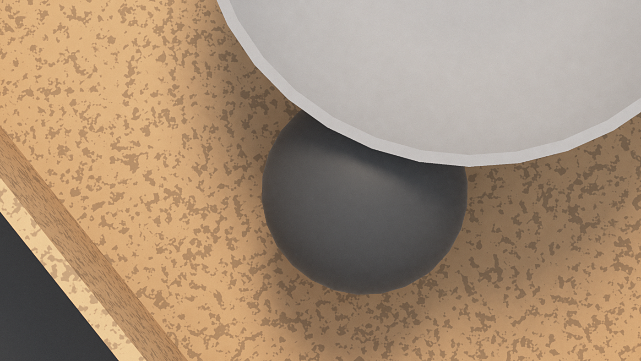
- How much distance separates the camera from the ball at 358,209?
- About 15.4 inches.
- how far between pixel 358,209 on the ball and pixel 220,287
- Approximately 2.8 inches.
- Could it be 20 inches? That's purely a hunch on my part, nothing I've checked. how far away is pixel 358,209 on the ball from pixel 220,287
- Close to 2.8 inches.
